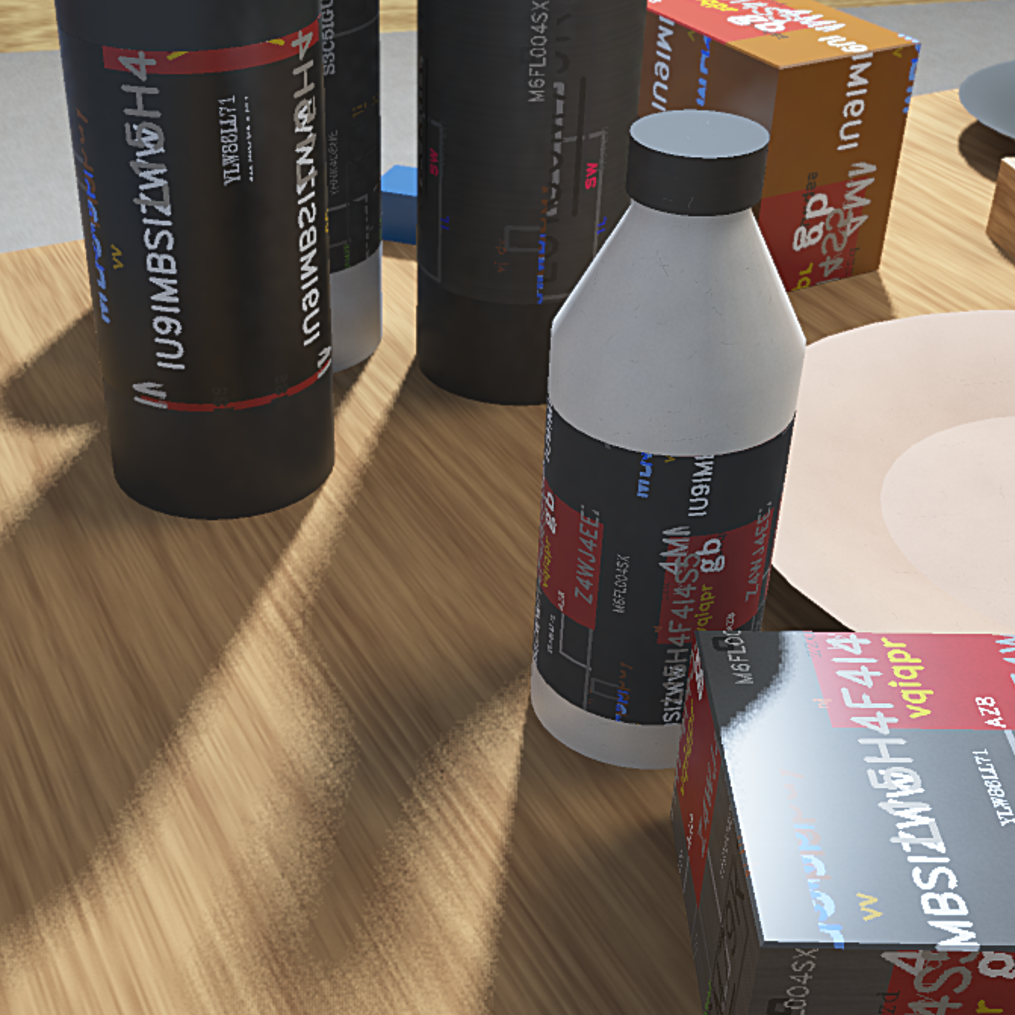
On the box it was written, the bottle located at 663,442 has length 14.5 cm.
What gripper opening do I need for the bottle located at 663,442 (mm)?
50 mm
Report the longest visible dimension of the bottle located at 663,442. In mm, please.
145 mm
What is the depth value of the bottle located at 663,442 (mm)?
316 mm
